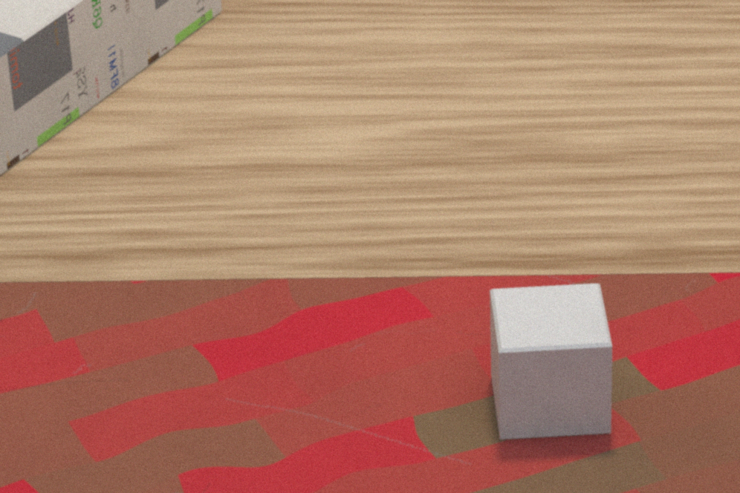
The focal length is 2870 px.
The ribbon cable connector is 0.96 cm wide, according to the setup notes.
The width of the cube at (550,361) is 3 cm.
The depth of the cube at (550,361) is 71 cm.
